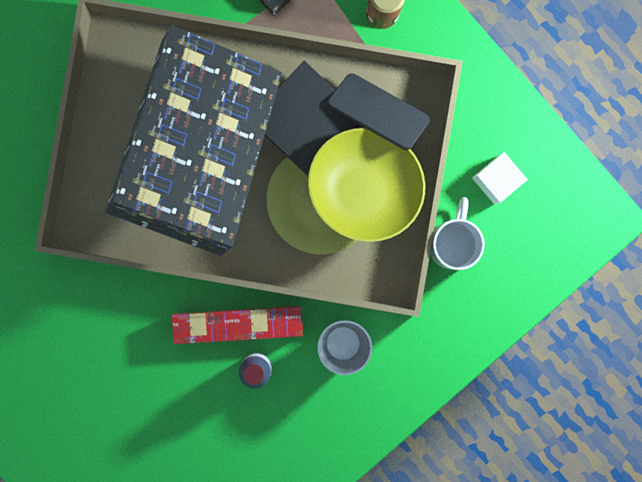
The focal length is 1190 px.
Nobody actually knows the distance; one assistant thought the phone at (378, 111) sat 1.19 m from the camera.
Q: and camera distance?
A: It's 1.85 m away.
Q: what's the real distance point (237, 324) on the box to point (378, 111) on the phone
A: About 0.4 m, straight-line.
